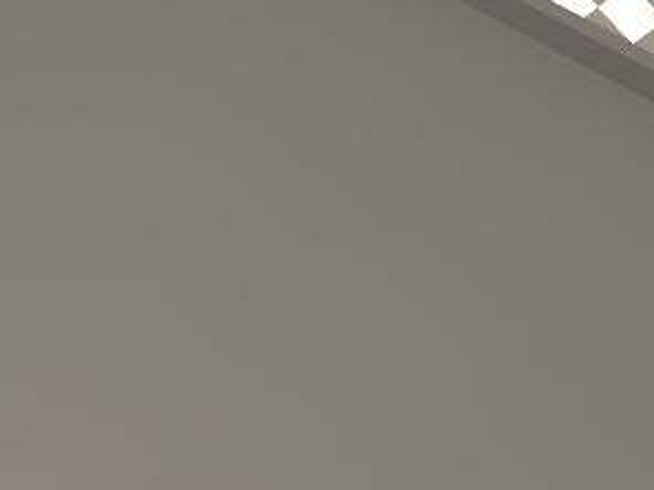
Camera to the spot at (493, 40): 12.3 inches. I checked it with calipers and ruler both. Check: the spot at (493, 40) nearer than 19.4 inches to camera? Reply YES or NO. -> YES
